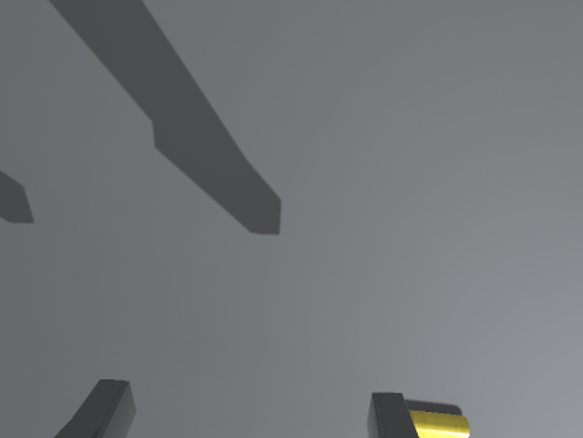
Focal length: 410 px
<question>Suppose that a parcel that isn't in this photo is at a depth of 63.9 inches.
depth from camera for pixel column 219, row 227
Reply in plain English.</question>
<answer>I'd say 6.5 inches.</answer>
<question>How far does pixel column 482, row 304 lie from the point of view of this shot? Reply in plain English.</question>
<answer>Estimated at 7.1 inches.</answer>
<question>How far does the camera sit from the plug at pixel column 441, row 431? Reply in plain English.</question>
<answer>8.2 inches, roughly.</answer>
